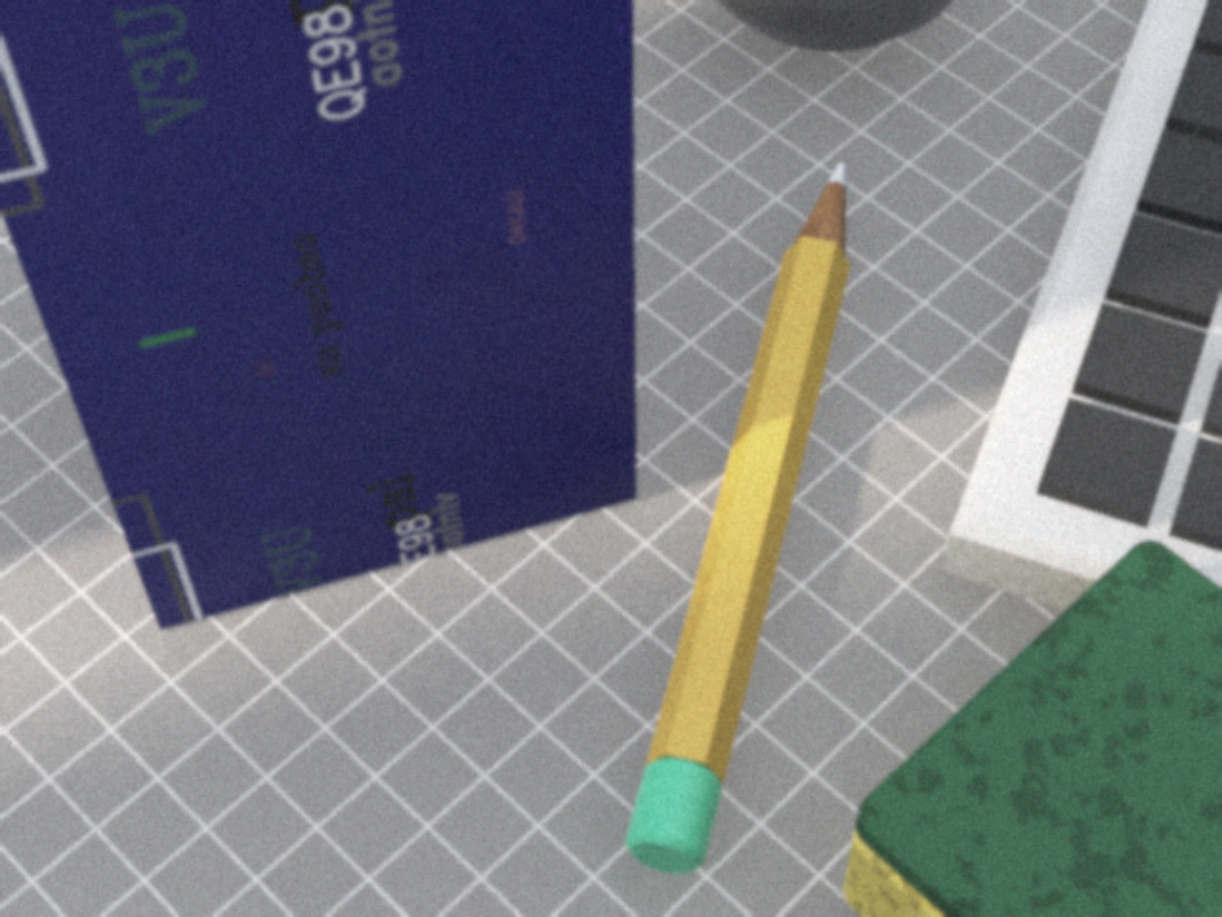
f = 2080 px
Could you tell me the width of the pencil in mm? 10
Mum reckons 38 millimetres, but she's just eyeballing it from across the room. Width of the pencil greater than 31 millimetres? nope
